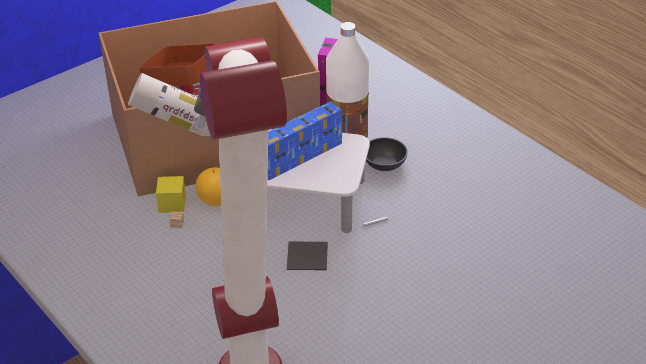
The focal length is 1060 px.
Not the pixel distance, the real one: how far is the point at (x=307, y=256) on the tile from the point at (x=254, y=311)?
40 centimeters

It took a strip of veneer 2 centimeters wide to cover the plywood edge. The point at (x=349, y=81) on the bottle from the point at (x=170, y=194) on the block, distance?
43 centimeters

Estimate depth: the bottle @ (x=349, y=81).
214 centimeters

